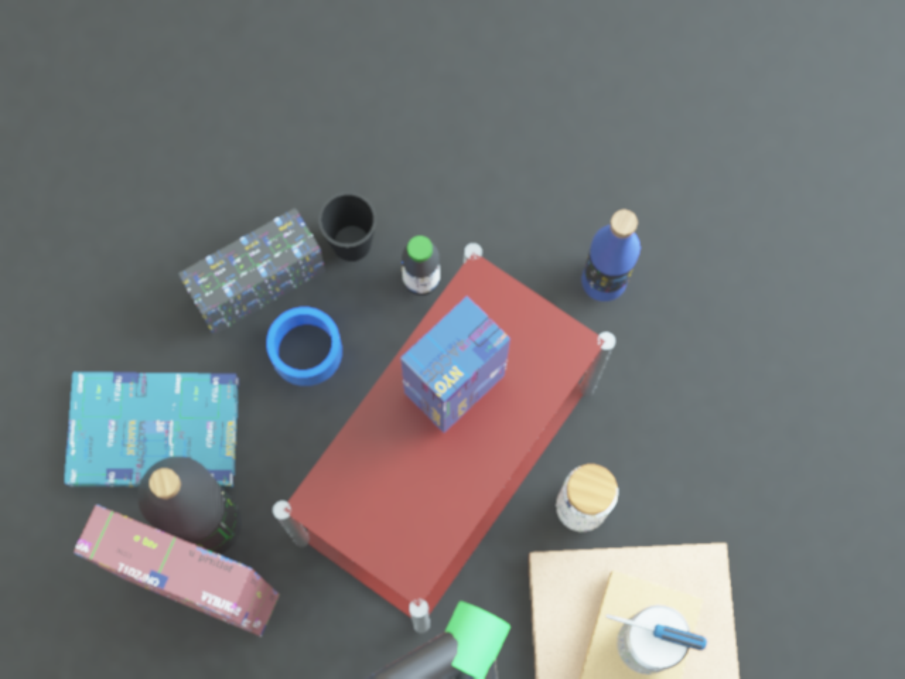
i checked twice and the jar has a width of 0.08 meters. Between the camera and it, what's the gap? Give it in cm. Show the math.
True size = 8.0 cm (your figure)
Endpoints: (563, 486), (610, 509)
Size in the image = √((610 - 563)² + (509 - 486)²) = 52 px
Focal length ≈ 1500 px
Distance = focal length · true size / size in the image = 1500 · 8.0 / 52 = 230.8 cm
